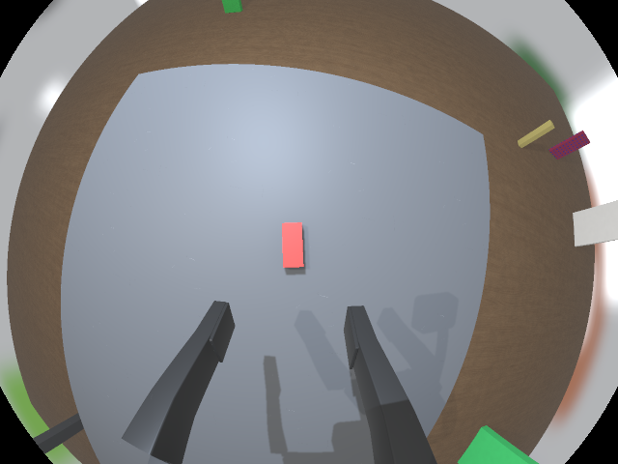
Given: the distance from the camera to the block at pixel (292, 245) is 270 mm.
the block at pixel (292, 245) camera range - 270 mm.
